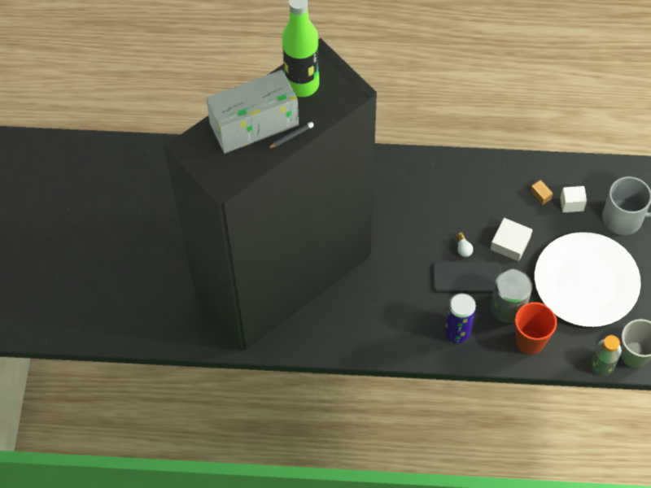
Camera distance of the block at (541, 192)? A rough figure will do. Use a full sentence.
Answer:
The distance from the camera to the block at (541, 192) is 3 m.
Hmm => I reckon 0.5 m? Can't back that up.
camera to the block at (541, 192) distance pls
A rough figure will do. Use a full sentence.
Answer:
Seen from the camera, the block at (541, 192) lies at a depth of 3 m.
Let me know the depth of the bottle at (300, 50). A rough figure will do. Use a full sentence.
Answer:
The depth at the bottle at (300, 50) is 2.3 m.
